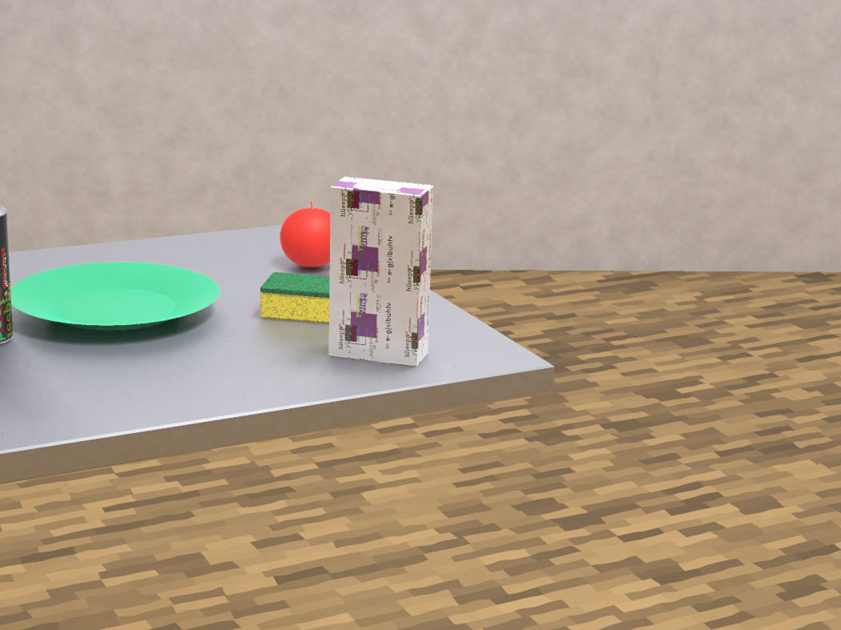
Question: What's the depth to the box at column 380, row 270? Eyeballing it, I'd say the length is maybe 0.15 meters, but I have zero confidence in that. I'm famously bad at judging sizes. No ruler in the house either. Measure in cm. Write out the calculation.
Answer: Physical size ≈ 17.6 cm
Edges: (376, 361), (382, 181)
Size in the image = √((382 − 376)² + (361 − 181)²) = 180 px
Focal length ≈ 1700 px
Distance = focal length × physical size / size in the image = 1700 × 17.6 / 180 = 166.2 cm
